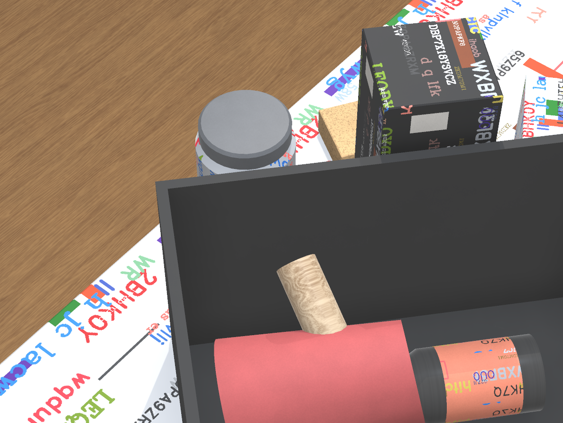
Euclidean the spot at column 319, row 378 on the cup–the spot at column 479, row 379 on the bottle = 5.9 in.
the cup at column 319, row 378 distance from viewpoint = 31.3 in.
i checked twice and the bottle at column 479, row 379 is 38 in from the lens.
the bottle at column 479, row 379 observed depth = 38 in.
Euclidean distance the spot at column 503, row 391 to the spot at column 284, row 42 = 69.1 in.
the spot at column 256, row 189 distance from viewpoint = 36.2 in.
